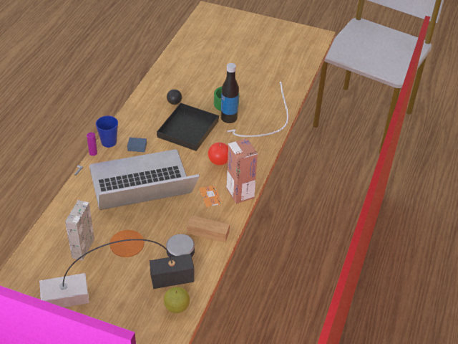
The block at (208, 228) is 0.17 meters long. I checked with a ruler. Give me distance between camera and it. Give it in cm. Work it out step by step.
Actual span = 17.0 cm, as given
Opposite edges: (188, 224), (228, 233)
Apparent span = √((228 − 188)² + (233 − 224)²) = 41 px
Focal length ≈ 740 px
Distance from the camera = focal length × actual span / apparent span = 740 × 17.0 / 41 = 306.8 cm
